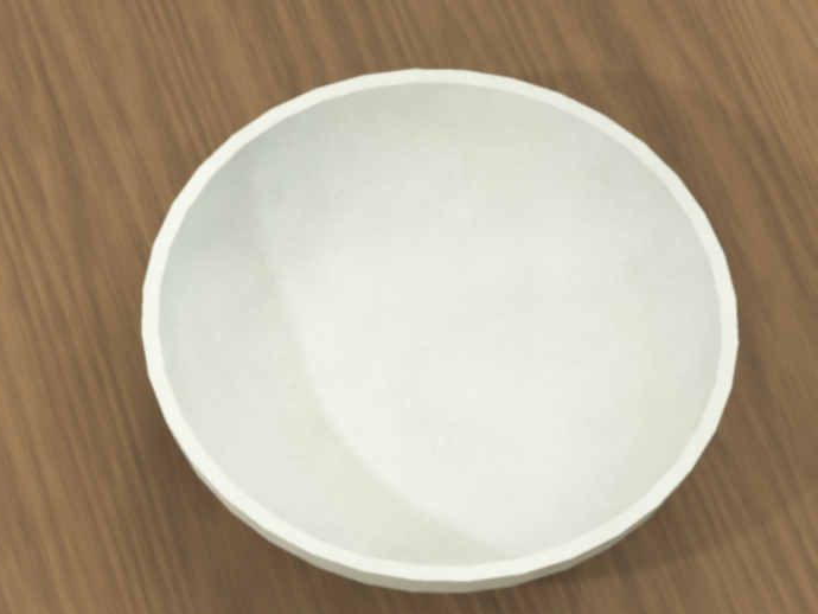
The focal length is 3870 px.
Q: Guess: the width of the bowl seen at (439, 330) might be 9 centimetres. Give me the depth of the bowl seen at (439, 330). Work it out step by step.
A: True size ≈ 11.3 cm
Edges: (142, 331), (736, 331)
Size in the image = 736 − 142 = 594 px
Distance = focal length × true size ÷ size in the image = 3870 × 11.3 ÷ 594 = 73.6 cm
